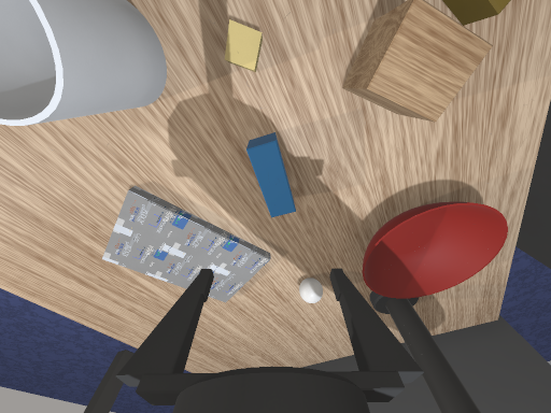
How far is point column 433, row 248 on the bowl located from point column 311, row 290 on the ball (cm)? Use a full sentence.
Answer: As the crow flies, point column 433, row 248 on the bowl to point column 311, row 290 on the ball is 21.5 cm.
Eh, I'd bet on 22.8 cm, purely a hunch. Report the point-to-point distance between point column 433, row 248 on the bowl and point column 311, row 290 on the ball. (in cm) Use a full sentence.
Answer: The vector from point column 433, row 248 on the bowl to point column 311, row 290 on the ball has a length of 21.5 cm.
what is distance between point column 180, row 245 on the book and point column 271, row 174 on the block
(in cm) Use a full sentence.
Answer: From point column 180, row 245 on the book to point column 271, row 174 on the block it is 18.8 cm.
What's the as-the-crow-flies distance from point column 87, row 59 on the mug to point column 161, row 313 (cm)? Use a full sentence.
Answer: The vector from point column 87, row 59 on the mug to point column 161, row 313 has a length of 45.7 cm.
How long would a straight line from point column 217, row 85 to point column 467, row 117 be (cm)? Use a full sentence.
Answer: Going straight from point column 217, row 85 to point column 467, row 117 covers 27.8 cm.
